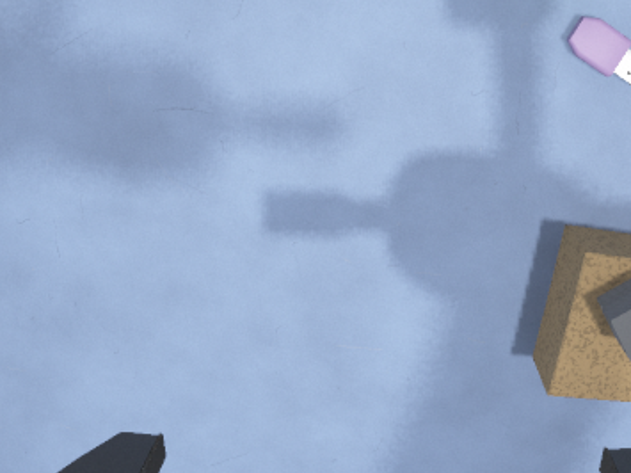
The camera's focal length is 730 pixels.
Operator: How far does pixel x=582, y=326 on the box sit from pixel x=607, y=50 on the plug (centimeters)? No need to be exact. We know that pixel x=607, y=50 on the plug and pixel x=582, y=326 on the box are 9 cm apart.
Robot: 9 cm
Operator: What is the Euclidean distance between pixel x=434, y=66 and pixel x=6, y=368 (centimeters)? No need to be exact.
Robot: 21 cm
